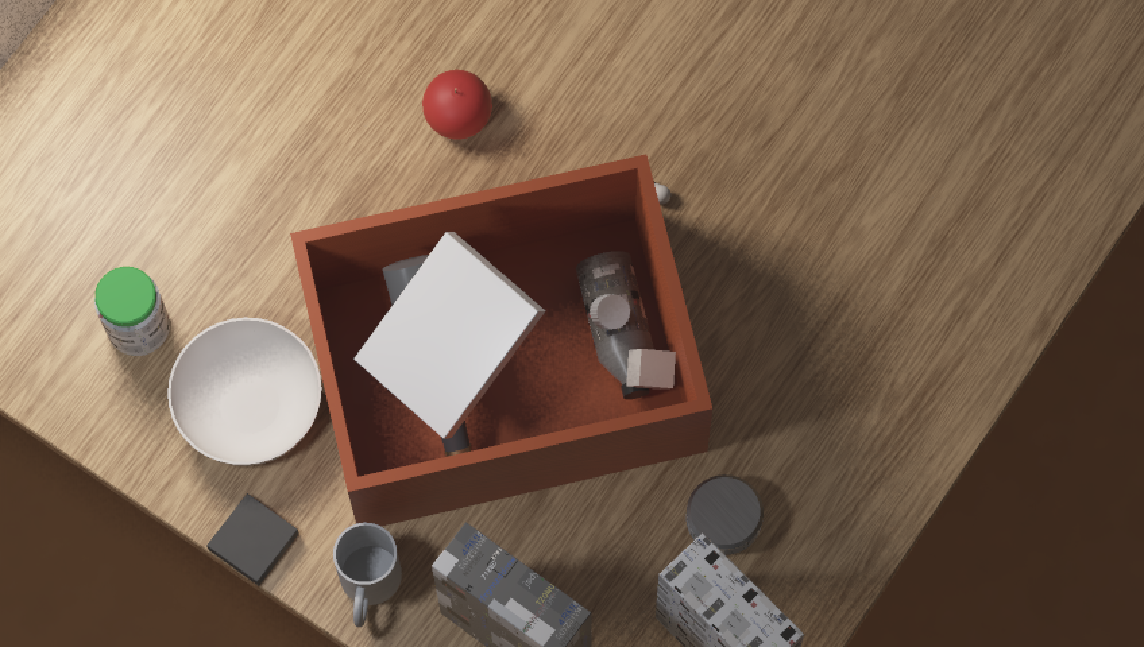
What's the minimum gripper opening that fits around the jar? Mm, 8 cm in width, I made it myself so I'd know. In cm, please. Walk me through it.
True size = 8.0 cm (from the question)
So the width is 8.0 cm.
